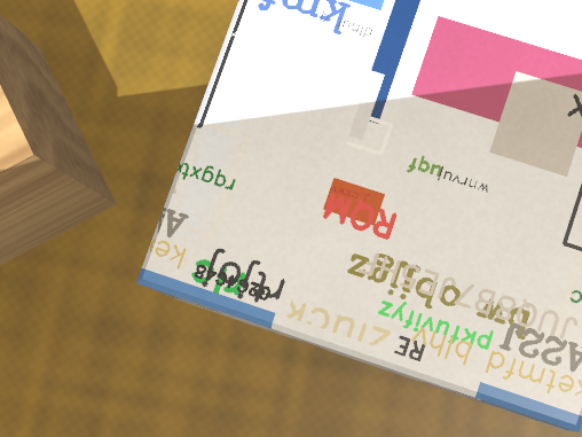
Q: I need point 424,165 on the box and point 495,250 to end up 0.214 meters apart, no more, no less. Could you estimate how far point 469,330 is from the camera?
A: 0.183 meters
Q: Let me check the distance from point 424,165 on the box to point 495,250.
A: 0.016 meters
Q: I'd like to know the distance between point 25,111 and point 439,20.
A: 0.061 meters
